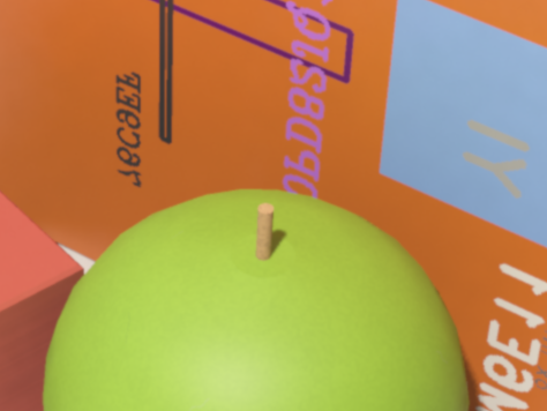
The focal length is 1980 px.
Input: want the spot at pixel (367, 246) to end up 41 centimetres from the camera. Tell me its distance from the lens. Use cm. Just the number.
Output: 33
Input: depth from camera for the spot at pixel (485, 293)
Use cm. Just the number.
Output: 35.6
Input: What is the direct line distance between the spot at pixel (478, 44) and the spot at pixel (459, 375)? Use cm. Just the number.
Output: 5.5
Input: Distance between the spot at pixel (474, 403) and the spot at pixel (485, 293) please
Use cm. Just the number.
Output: 2.8
